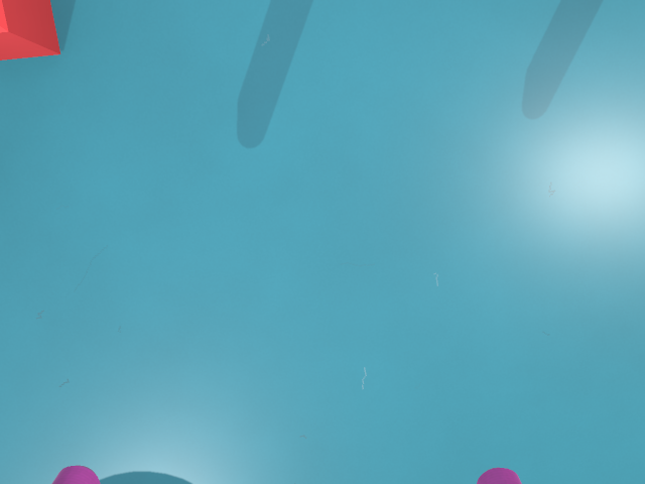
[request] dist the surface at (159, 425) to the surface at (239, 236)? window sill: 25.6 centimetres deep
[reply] around 7.5 centimetres
